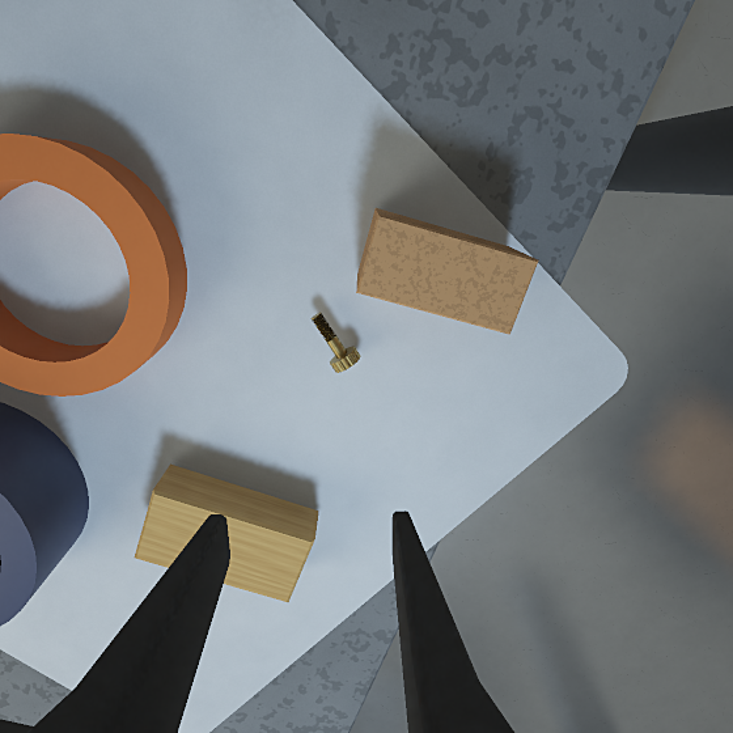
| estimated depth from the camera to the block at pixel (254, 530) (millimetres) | 256 |
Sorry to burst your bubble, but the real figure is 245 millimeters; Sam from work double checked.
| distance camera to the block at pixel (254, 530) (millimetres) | 245 |
